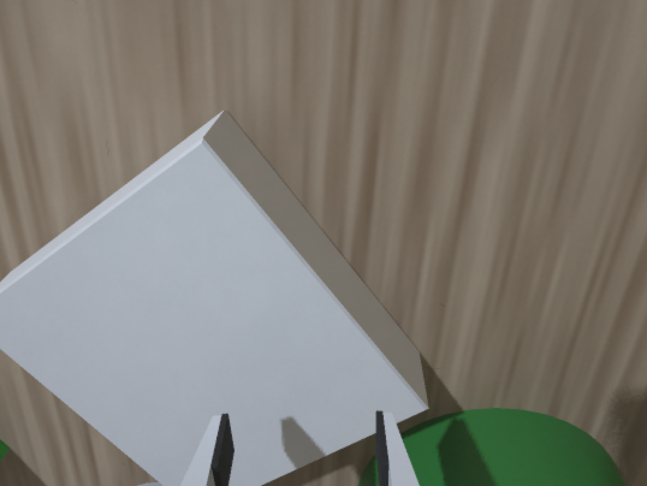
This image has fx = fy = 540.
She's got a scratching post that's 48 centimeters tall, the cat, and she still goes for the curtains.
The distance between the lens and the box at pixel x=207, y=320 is 16 centimeters.
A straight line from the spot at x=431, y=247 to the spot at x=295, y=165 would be 5 centimeters long.
